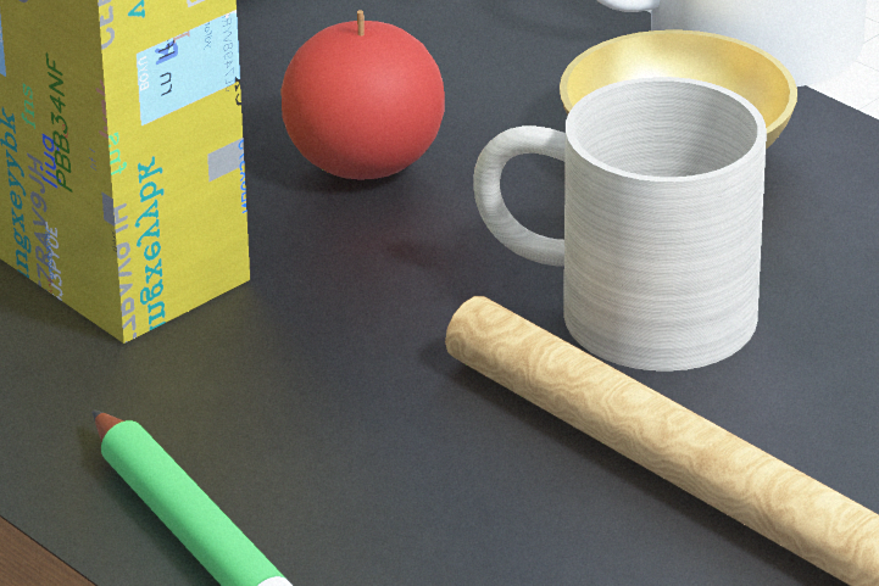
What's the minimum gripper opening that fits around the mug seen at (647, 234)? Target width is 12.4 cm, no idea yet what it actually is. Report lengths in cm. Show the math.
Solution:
Depth ≈ 117.7 cm
Opposite edges: (480, 215), (761, 228)
Size in pixels = √((761 - 480)² + (228 - 215)²) = 281 px
Focal length ≈ 3210 px
Real size = depth × size in pixels / focal length = 117.7 × 281 / 3210 = 10.3 cm
